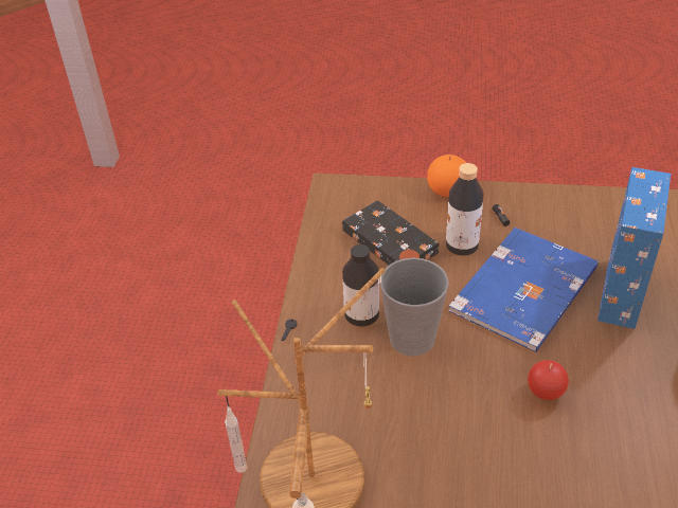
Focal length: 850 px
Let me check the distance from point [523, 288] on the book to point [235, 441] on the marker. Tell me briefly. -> Approximately 59.9 centimeters.
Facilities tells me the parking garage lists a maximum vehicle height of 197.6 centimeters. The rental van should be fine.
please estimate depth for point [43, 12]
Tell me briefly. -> Point [43, 12] sits about 384.4 centimeters away.
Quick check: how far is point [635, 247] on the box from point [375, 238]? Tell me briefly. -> The distance is about 45.6 centimeters.
